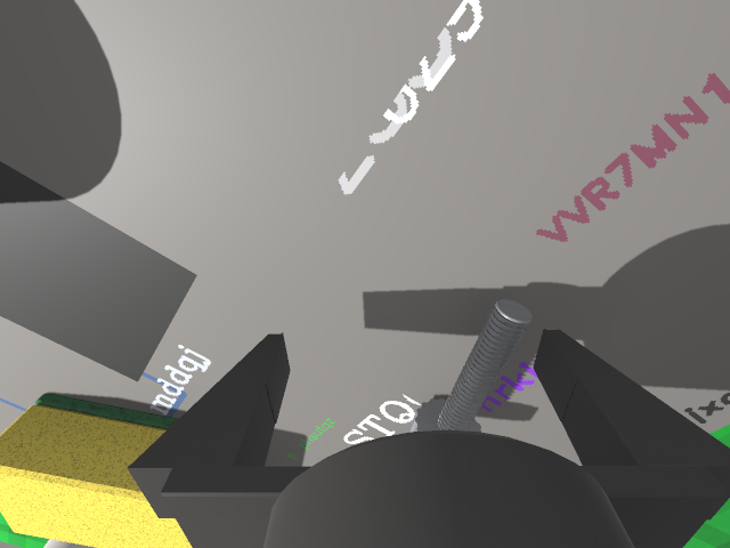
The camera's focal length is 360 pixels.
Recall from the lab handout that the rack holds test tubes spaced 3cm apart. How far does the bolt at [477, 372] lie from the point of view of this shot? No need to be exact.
About 12cm.
